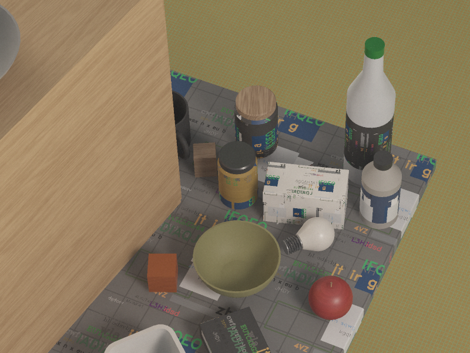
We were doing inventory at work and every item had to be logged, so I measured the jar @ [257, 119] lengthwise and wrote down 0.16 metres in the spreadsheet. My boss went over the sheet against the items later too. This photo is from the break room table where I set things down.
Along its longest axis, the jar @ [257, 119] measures 0.16 metres.
